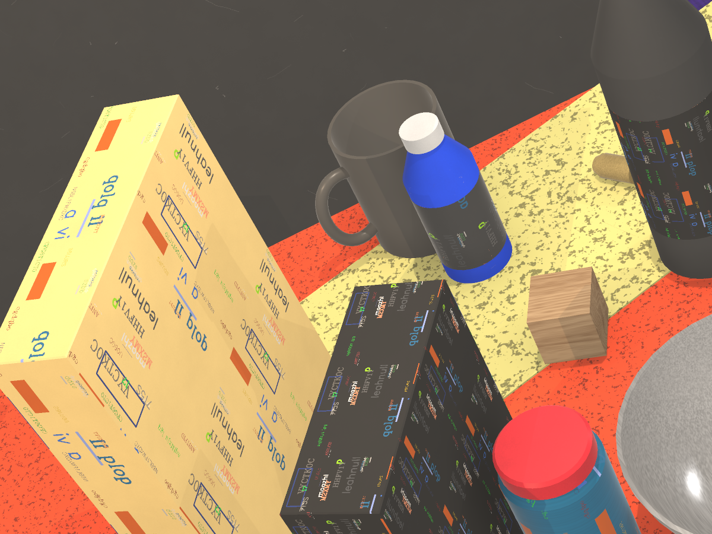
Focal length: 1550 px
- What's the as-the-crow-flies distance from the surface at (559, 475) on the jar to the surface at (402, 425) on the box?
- Roughly 101 millimeters
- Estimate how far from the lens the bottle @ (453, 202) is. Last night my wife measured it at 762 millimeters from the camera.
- 762 millimeters
